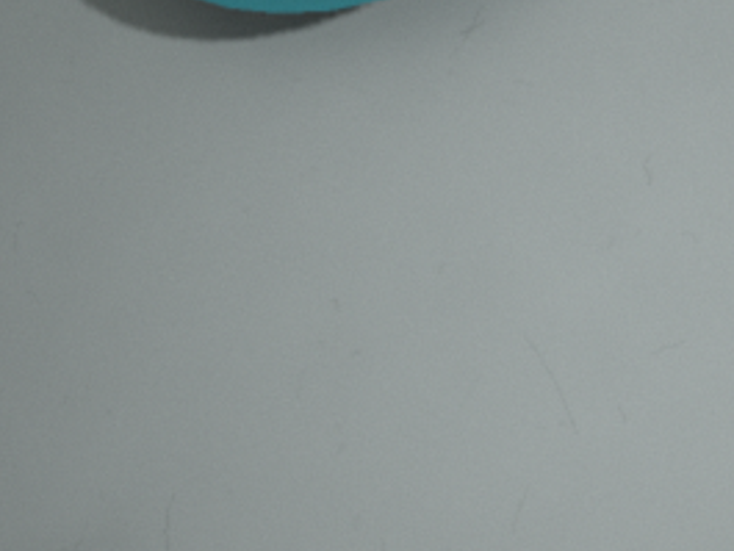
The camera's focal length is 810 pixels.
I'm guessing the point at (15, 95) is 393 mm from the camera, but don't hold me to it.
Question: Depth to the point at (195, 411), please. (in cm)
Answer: 20.9 centimetres.

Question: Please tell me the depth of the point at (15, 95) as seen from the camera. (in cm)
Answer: 27 centimetres.

